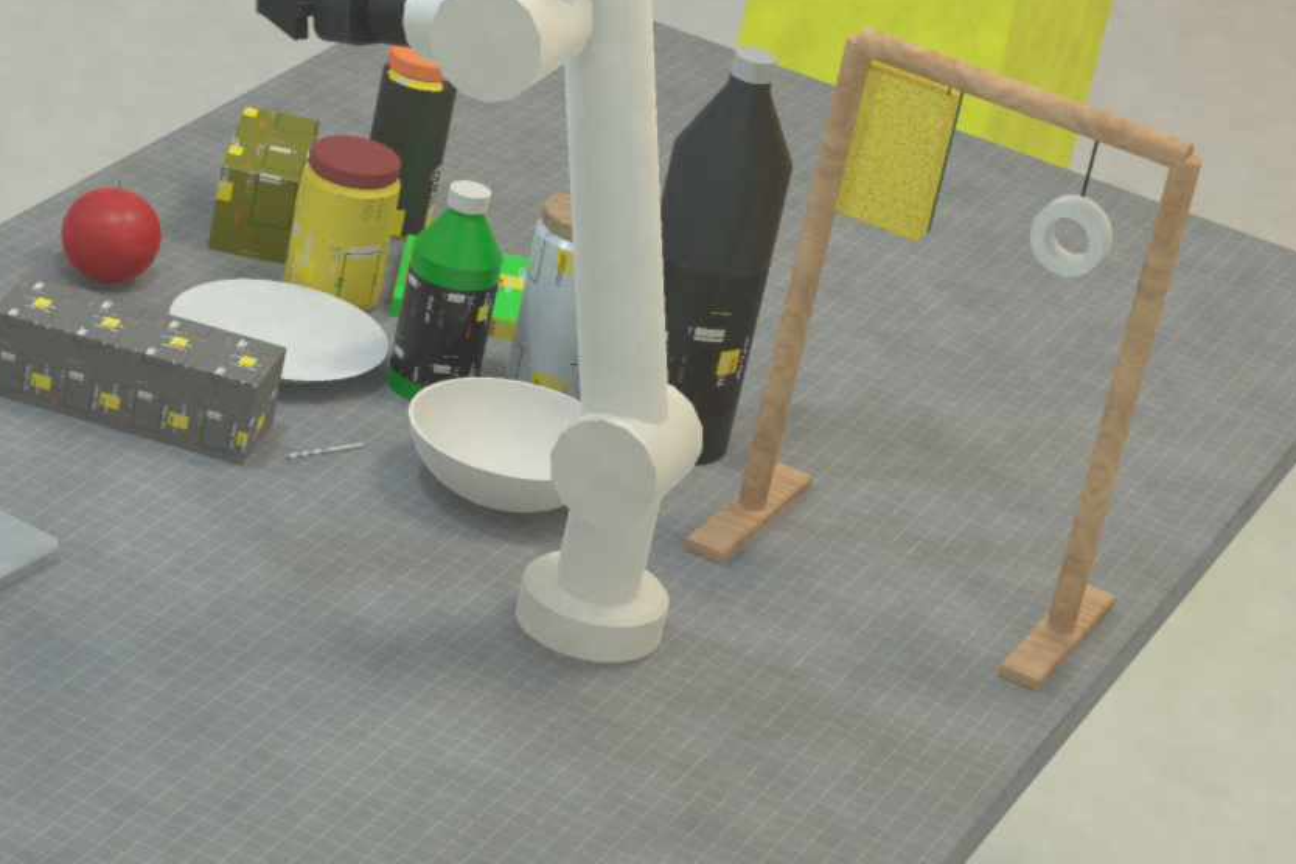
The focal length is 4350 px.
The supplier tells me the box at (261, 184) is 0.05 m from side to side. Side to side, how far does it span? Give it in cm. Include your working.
Physical size = 5.0 cm (given)
So the width is 5.0 cm.
